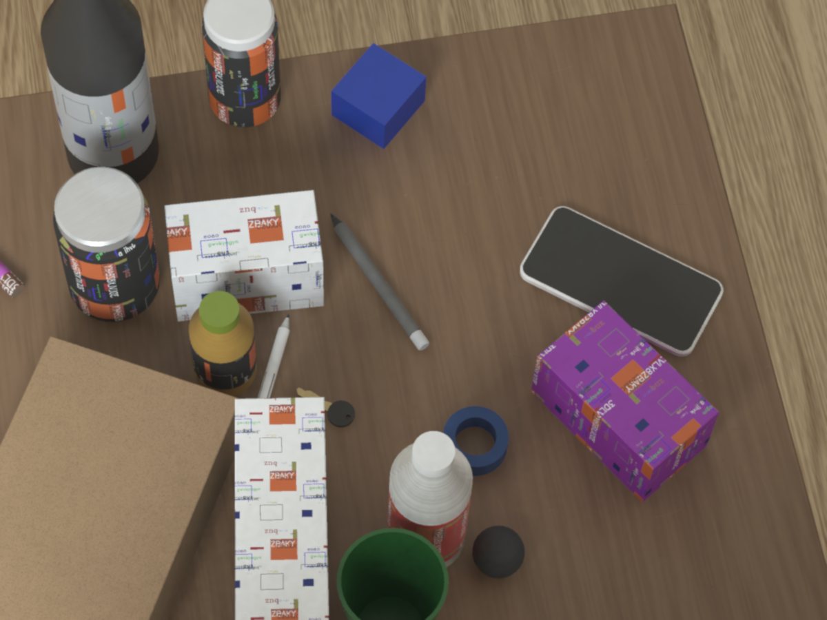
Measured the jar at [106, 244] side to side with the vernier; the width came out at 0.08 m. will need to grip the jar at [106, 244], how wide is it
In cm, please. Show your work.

Real span = 8.0 cm, as given
So the width is 8.0 cm.
